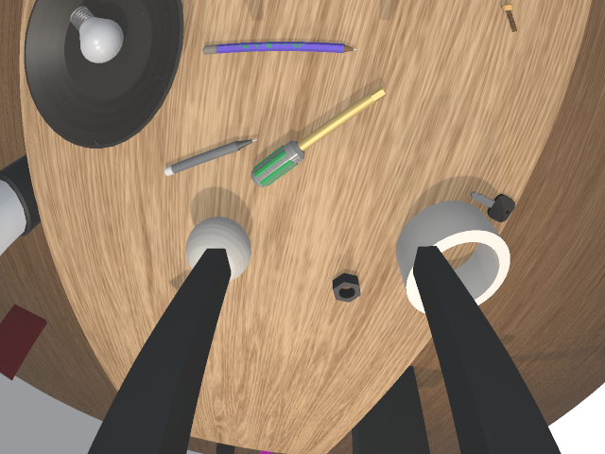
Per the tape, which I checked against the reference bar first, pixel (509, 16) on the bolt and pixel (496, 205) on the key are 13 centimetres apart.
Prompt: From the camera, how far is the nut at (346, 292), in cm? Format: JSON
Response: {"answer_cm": 24}

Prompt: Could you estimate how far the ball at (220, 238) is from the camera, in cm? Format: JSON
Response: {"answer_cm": 18}

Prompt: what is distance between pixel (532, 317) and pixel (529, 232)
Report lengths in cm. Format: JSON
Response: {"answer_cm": 56}

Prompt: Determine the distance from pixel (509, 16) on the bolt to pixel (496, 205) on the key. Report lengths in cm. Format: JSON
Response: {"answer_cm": 13}

